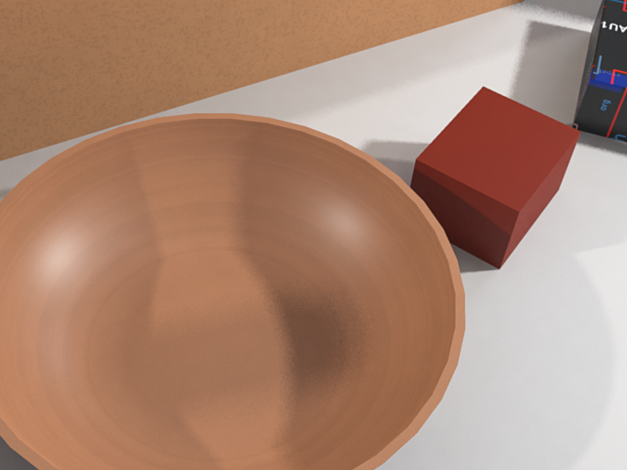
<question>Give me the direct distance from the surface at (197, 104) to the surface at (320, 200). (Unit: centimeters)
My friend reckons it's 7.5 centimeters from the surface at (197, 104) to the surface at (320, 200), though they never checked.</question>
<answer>I get 8.9 centimeters.</answer>
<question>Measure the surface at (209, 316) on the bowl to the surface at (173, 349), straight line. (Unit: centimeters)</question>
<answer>Close to 1.8 centimeters.</answer>
